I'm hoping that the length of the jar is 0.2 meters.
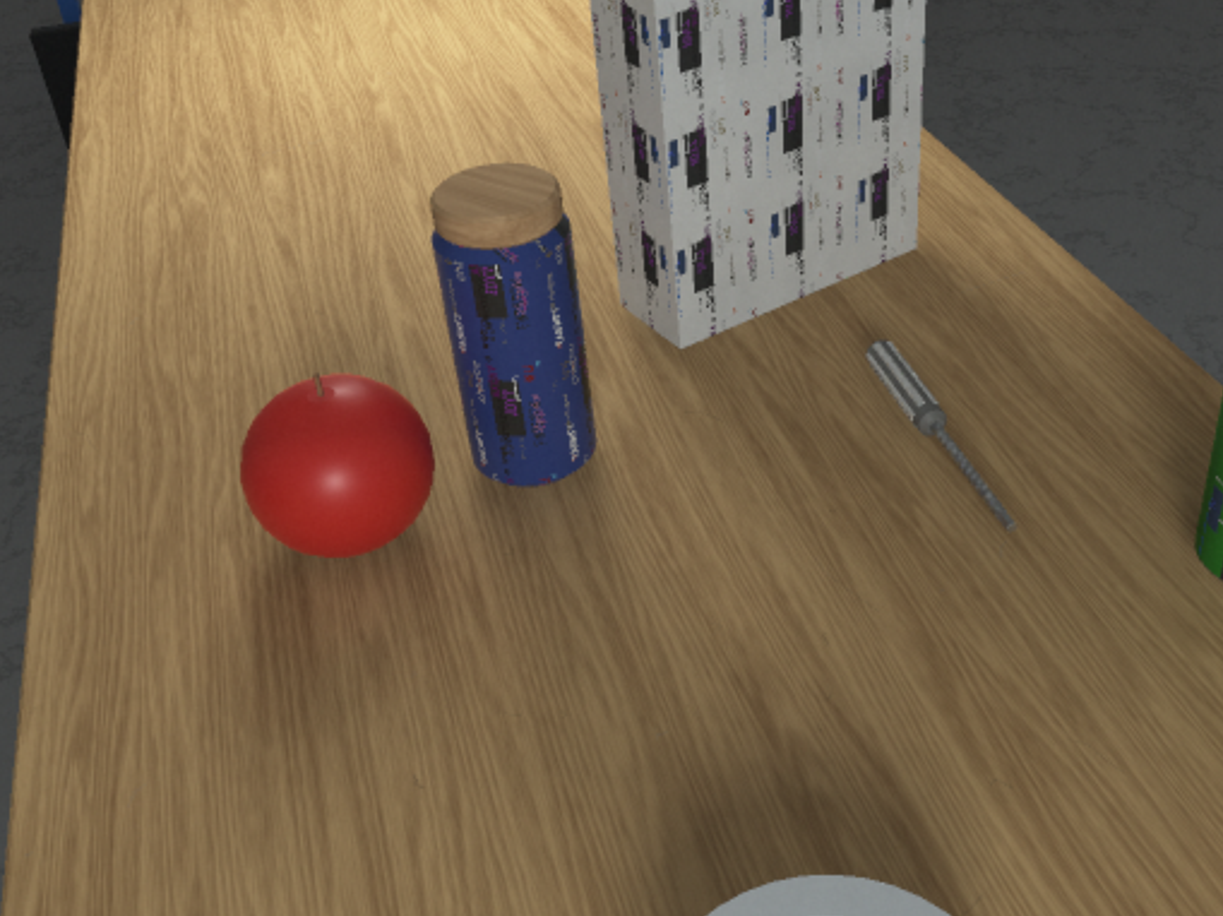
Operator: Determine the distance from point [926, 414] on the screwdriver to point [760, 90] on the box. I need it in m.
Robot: 0.183
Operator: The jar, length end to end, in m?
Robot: 0.148
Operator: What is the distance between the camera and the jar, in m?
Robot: 0.6
